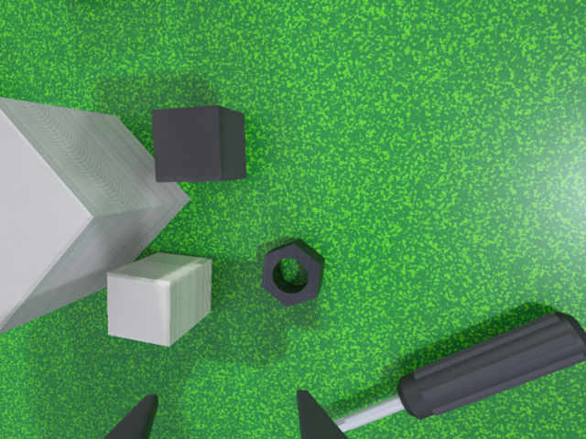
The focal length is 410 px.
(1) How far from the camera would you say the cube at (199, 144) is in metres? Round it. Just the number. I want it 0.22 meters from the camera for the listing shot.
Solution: 0.16
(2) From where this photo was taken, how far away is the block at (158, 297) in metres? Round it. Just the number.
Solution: 0.16
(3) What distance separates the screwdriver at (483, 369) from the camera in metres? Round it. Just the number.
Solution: 0.16
